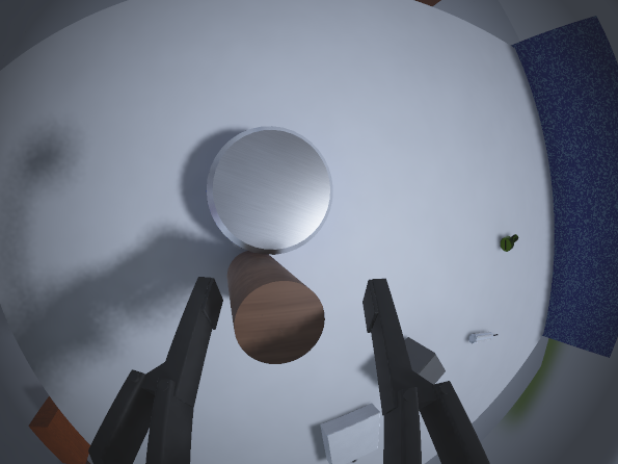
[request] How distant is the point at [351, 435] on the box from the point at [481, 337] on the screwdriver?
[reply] 23.9cm
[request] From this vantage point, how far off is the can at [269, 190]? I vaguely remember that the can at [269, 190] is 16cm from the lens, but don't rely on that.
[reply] 15.3cm
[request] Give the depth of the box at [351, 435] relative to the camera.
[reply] 21.7cm
